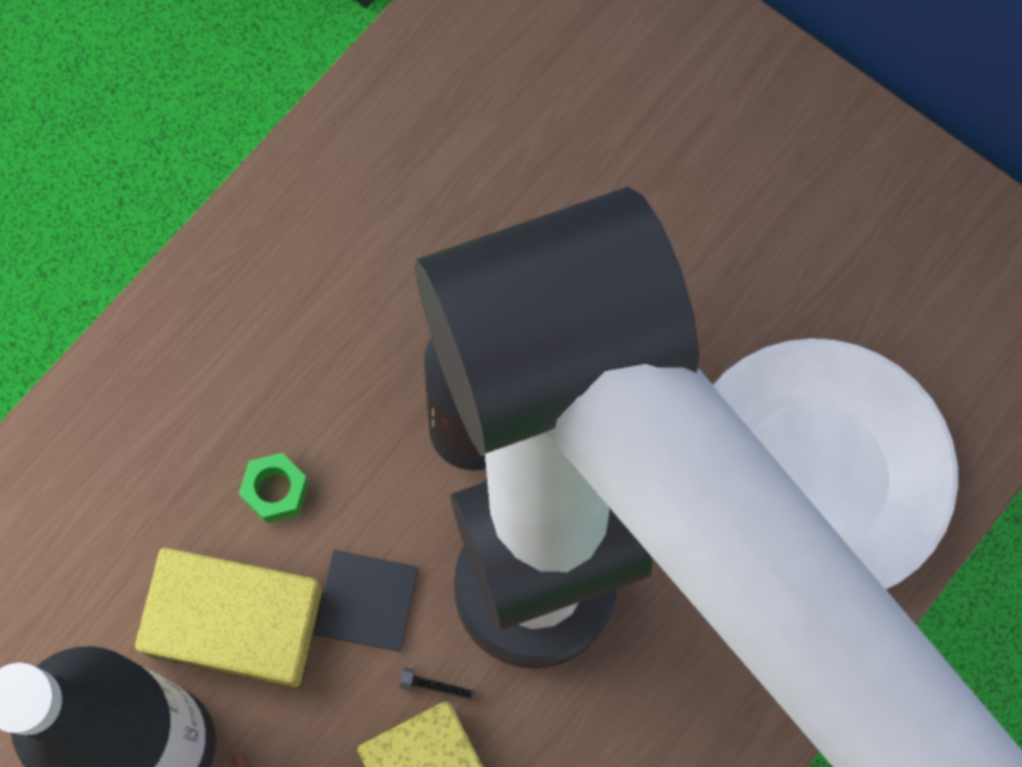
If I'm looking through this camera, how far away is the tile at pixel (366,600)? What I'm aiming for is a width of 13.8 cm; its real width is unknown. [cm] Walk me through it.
True size ≈ 5.6 cm
Edge pixels: (324, 591), (408, 609)
Apparent size = sqrt((408 - 324)^2 + (609 - 591)^2) = 86 px
Focal length ≈ 1440 px
Depth = focal length * true size / apparent size = 1440 * 5.6 / 86 = 93.8 cm
